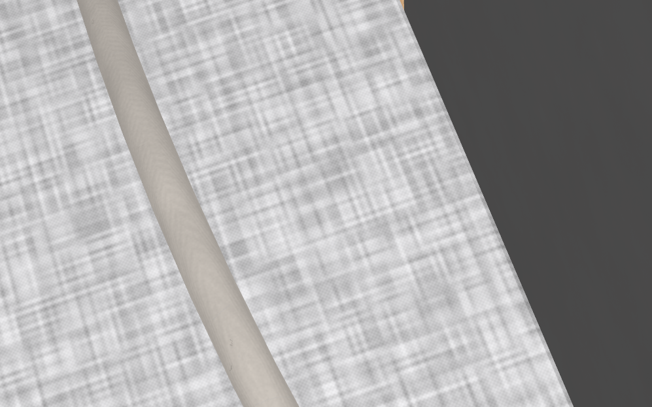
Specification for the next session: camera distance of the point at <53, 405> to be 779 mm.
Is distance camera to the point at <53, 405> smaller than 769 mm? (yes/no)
yes
